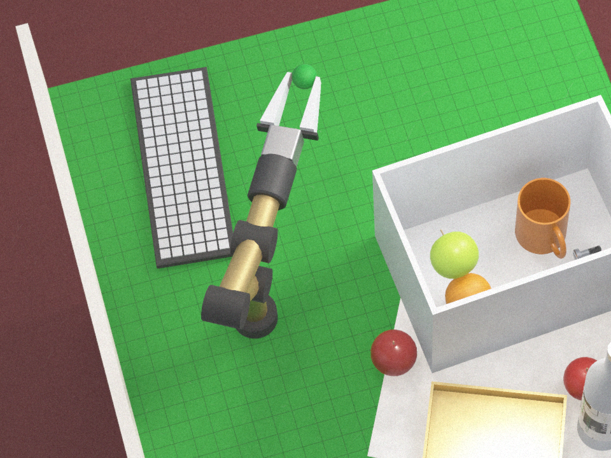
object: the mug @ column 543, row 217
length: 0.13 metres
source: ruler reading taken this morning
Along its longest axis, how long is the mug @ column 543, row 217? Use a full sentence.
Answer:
The overall length of the mug @ column 543, row 217 works out to 0.13 metres.
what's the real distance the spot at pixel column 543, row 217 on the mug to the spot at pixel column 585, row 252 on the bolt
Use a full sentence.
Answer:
A straight line from the spot at pixel column 543, row 217 on the mug to the spot at pixel column 585, row 252 on the bolt would be 0.1 metres long.
